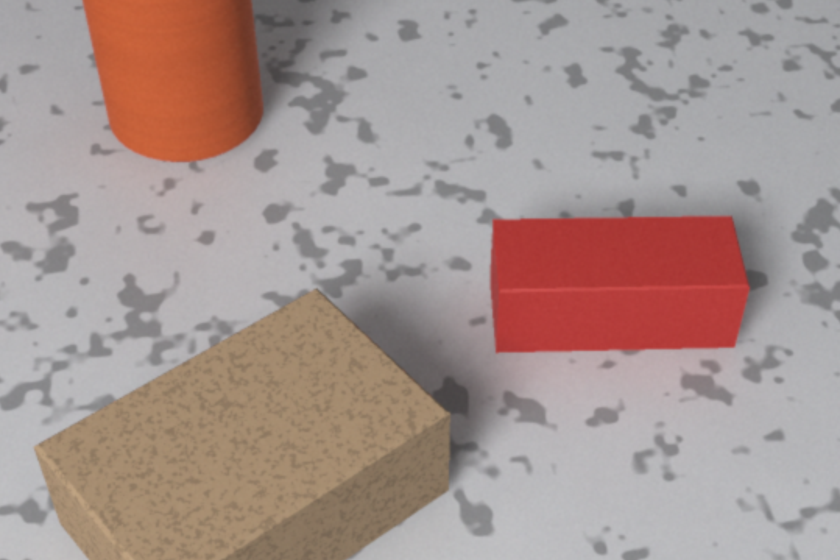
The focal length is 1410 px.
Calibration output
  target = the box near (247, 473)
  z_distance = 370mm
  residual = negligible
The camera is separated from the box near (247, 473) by 370mm.
